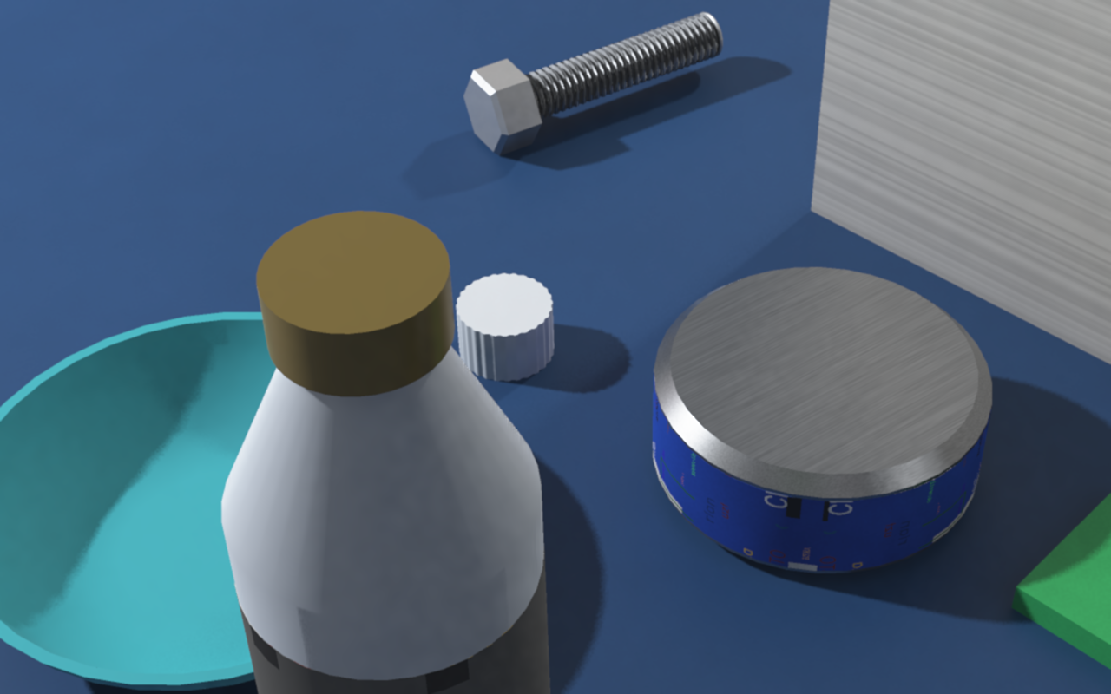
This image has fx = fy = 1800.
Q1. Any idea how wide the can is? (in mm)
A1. about 83mm

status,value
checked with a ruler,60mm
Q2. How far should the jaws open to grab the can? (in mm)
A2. 60mm

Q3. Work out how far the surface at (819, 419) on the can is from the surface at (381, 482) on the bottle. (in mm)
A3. about 130mm

